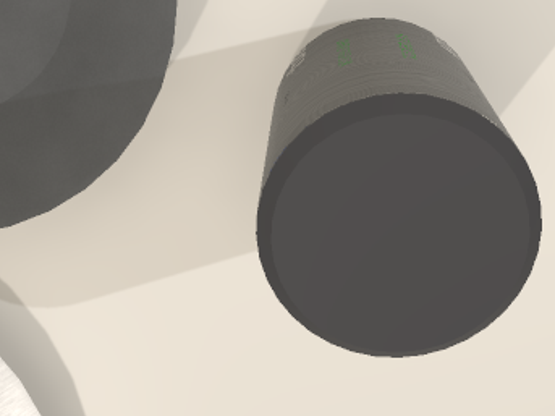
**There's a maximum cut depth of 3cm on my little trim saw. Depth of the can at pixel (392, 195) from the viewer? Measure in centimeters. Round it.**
about 23cm

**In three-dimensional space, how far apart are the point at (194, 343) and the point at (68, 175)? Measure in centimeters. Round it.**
about 9cm

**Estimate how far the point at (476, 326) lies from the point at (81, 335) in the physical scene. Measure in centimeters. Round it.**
about 19cm

